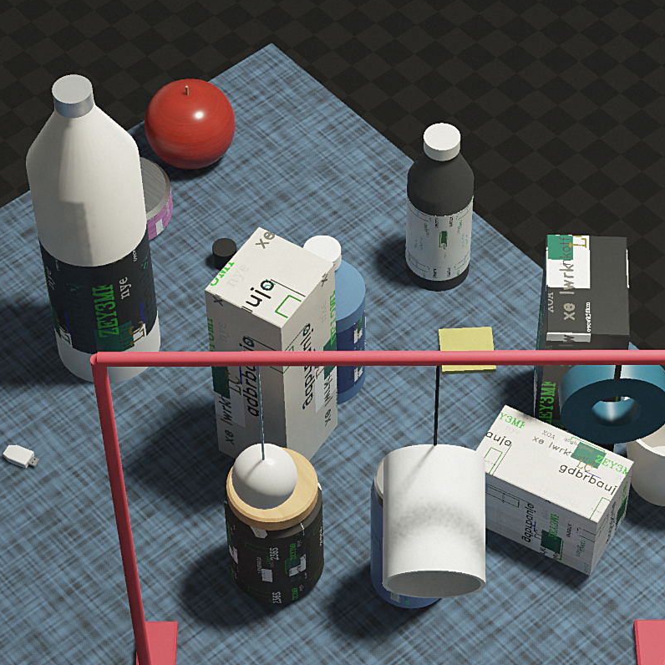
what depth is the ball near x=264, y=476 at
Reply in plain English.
I'd estimate 4.8 ft.
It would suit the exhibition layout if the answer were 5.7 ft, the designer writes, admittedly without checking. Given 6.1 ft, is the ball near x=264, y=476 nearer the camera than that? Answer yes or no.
yes
